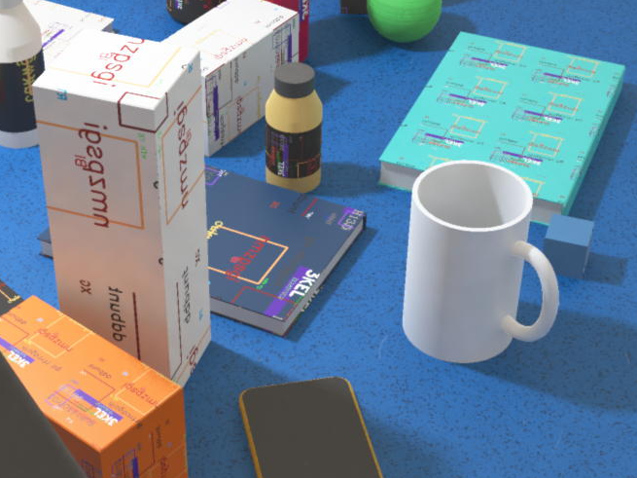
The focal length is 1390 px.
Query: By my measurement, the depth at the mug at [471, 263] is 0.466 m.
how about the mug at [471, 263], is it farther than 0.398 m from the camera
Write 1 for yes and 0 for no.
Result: 1
